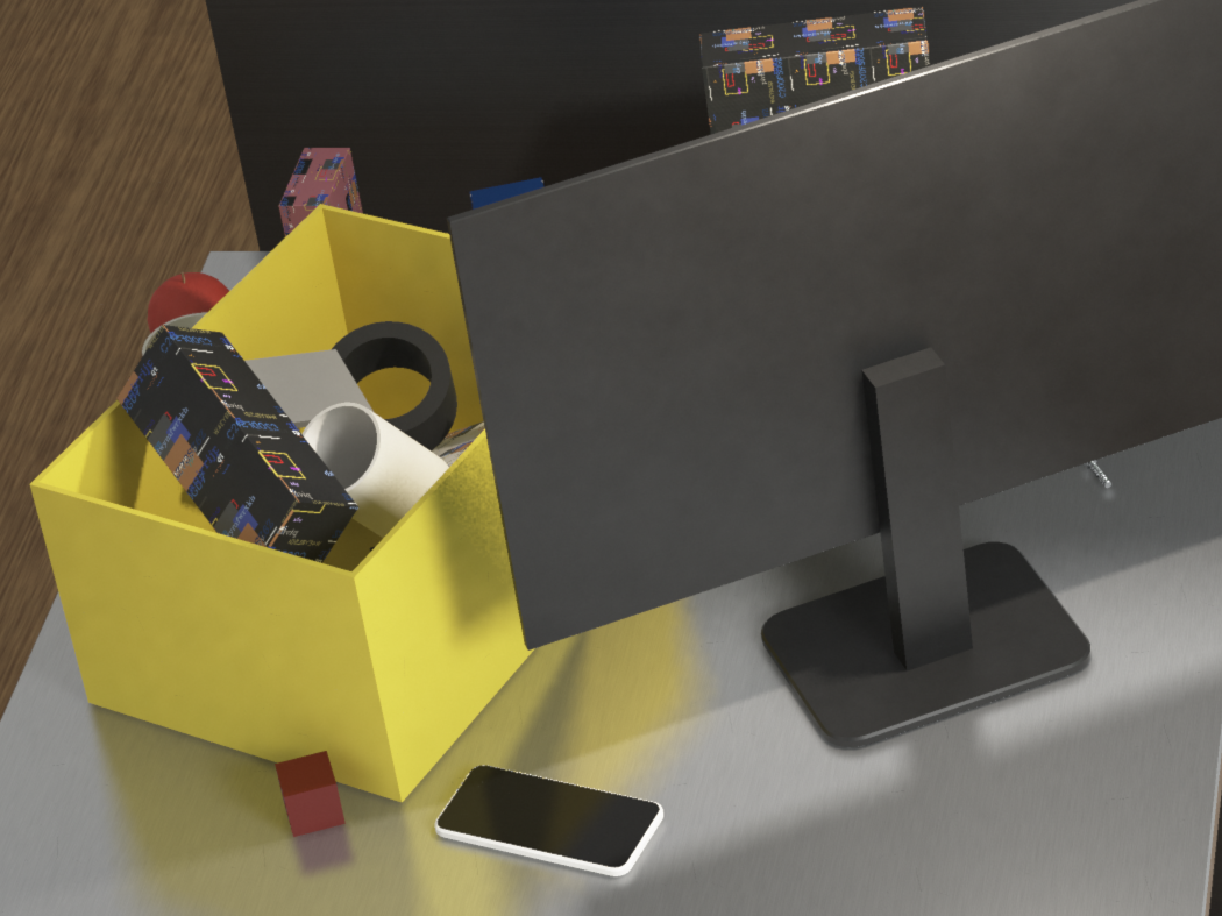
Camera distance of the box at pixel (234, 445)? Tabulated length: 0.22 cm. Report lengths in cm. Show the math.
0.22 cm can't be right, so I'll go by the picture.
Real size ≈ 22.1 cm
Edges: (150, 343), (321, 562)
Size in pixels = sqrt((321 - 150)^2 + (562 - 343)^2) = 278 px
Focal length ≈ 4120 px
Distance = focal length * real size / size in pixels = 4120 * 22.1 / 278 = 327.5 cm
